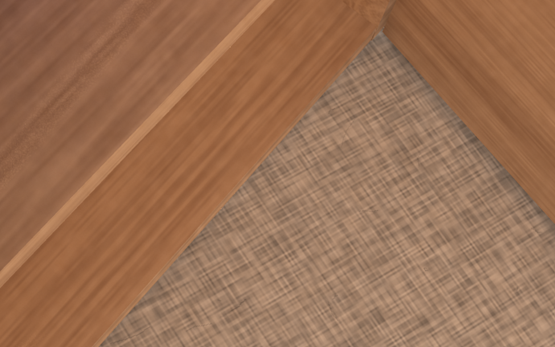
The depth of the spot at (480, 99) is 670 mm.
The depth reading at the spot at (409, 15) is 679 mm.
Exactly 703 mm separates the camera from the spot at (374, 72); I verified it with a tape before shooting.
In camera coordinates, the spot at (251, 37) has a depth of 682 mm.
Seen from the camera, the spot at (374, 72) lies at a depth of 703 mm.
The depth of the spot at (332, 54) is 685 mm.
